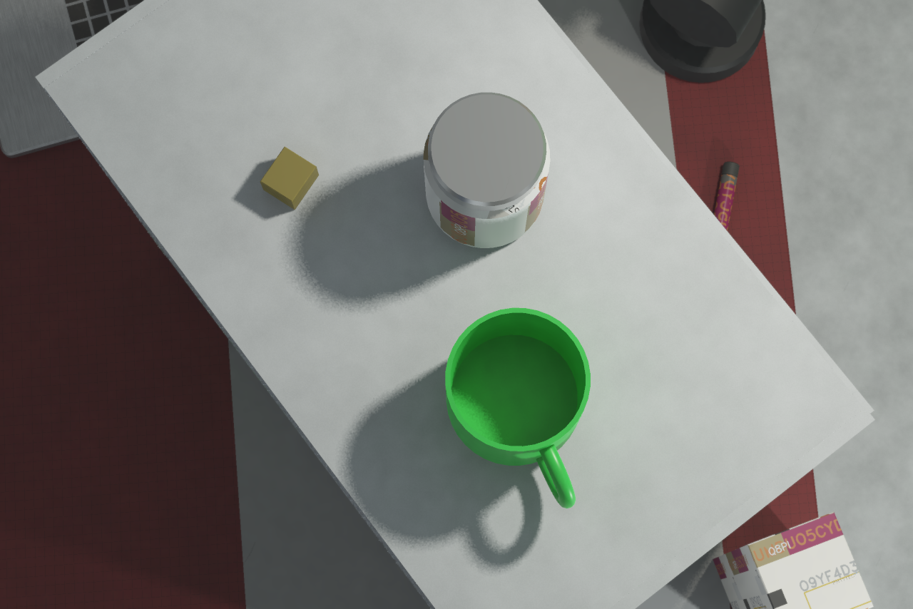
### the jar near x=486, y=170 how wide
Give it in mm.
75 mm

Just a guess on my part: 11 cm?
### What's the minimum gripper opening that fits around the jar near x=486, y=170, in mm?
75 mm

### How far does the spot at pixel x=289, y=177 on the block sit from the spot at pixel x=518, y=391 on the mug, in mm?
199 mm

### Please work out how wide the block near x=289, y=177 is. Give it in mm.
28 mm

